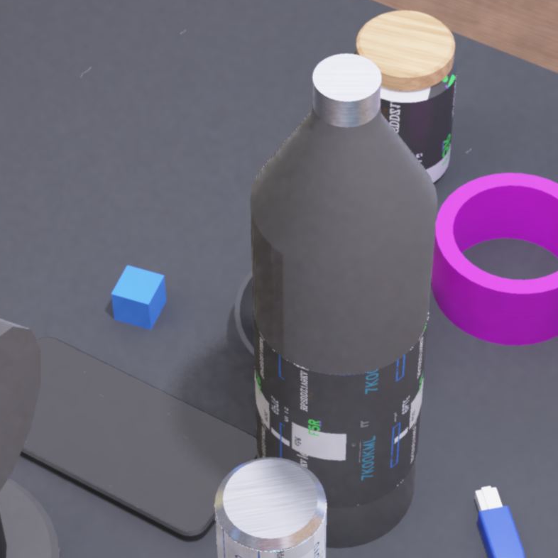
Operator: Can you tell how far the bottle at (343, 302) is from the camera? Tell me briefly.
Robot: 0.877 m from the camera.
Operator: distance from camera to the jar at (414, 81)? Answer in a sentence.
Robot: Its depth is about 1.134 m.
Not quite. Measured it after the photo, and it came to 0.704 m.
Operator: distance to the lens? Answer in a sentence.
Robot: The stated value is 0.704 m.
